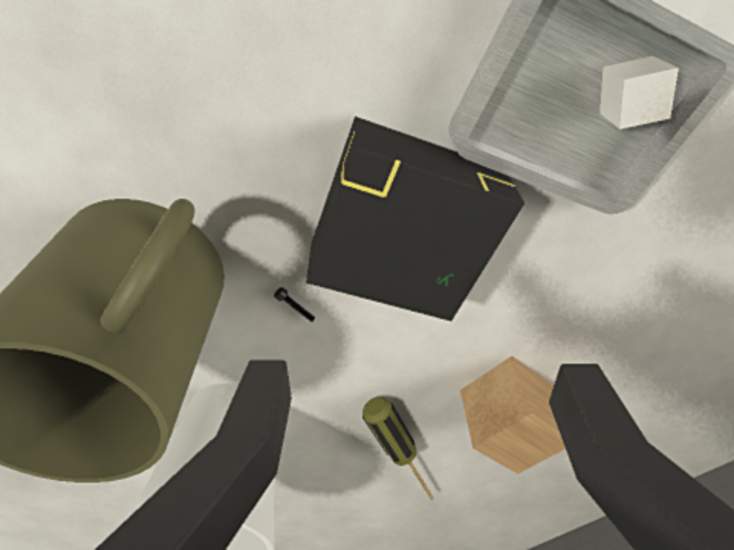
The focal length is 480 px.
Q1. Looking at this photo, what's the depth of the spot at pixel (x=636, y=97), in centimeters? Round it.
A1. Roughly 19 cm.

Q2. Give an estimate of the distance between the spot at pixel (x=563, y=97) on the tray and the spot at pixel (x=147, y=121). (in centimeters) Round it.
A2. Around 18 cm, point to point.

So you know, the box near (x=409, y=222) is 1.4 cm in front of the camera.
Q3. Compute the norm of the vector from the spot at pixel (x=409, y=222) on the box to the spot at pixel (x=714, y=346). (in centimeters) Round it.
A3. ~24 cm

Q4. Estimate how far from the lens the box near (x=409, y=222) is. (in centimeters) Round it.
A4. I think there's been a mix-up: it looks like 20 cm, not 1.4 cm.

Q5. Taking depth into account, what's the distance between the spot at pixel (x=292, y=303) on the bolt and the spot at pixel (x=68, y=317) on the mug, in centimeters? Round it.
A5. It comes to 12 cm.

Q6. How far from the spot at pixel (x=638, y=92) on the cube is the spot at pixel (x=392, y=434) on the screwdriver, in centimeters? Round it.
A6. Around 24 cm.

